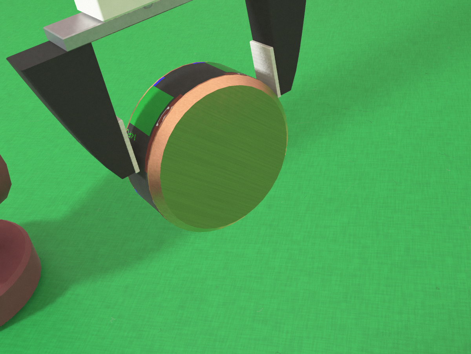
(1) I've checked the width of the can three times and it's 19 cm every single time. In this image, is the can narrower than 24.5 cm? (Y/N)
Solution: Y.
